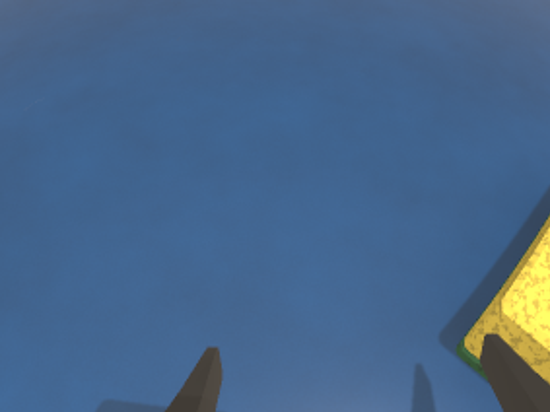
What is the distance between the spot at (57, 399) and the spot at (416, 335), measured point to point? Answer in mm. 117
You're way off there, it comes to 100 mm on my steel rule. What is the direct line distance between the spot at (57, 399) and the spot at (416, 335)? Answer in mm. 100
